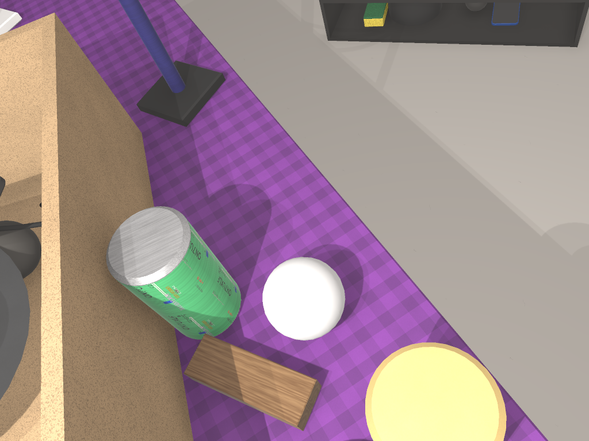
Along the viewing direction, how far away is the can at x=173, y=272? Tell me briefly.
I'd say 34.9 centimeters.
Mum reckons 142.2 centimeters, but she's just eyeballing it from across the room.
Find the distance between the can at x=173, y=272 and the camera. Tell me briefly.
Maybe 34.9 centimeters.
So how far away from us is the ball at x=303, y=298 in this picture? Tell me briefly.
37.3 centimeters, roughly.
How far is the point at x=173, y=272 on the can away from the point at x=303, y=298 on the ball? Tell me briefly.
Estimated: 9.7 centimeters.
